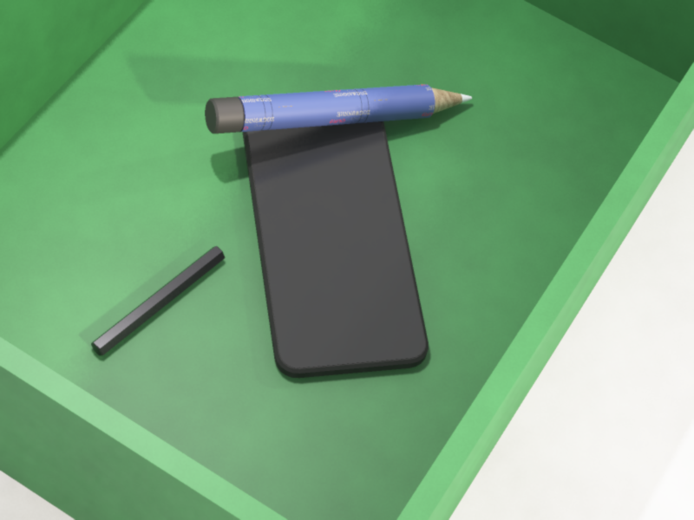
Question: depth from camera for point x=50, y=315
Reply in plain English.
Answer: 0.694 m or so.

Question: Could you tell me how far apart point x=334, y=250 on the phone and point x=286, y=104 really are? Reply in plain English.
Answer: My estimate is 0.077 m.

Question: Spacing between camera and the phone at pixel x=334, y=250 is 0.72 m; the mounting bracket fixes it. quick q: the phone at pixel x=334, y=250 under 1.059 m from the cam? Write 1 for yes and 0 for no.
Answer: 1

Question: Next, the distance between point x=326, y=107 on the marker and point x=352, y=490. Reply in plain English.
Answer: I get 0.196 m.

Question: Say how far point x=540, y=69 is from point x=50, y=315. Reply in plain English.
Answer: Straight line: 0.302 m.

